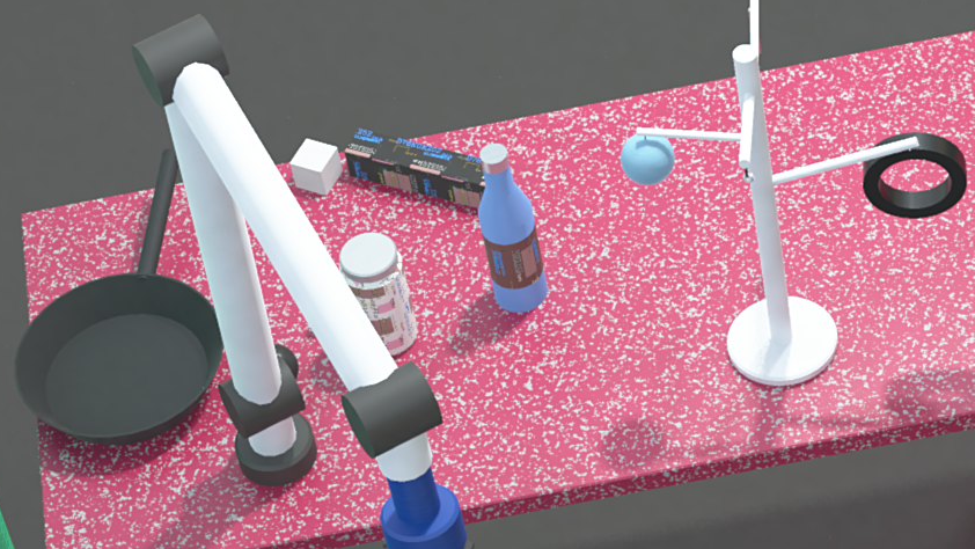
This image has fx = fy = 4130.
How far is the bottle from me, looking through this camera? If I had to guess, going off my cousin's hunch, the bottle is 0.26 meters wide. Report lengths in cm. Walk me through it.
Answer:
Physical span ≈ 5.9 cm
Edge pixels: (481, 233), (533, 222)
Apparent span = sqrt((533 - 481)^2 + (233 - 222)^2) = 53 px
Distance = focal length * physical span / apparent span = 4130 * 5.9 / 53 = 459.8 cm
